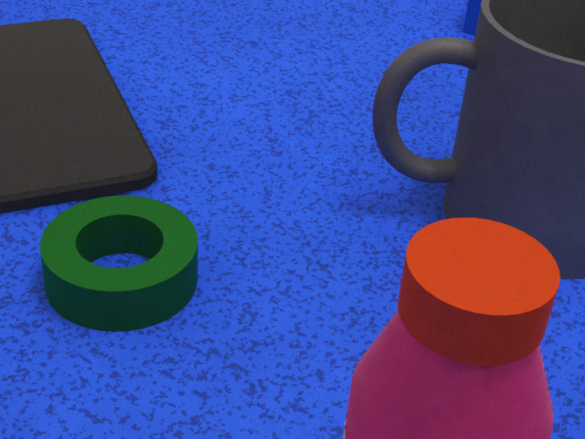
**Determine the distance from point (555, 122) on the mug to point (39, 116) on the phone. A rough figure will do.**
0.23 meters

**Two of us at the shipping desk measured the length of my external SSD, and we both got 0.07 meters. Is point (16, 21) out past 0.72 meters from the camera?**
nope

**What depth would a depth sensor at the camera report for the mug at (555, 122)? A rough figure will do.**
0.34 meters

